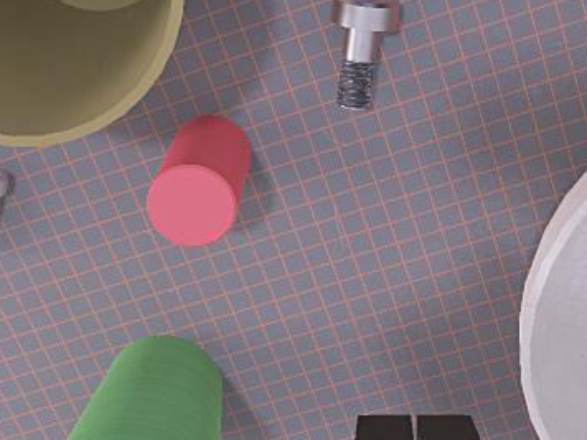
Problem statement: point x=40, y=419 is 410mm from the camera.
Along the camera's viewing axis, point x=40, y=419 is 410mm out.
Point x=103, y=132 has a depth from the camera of 356mm.
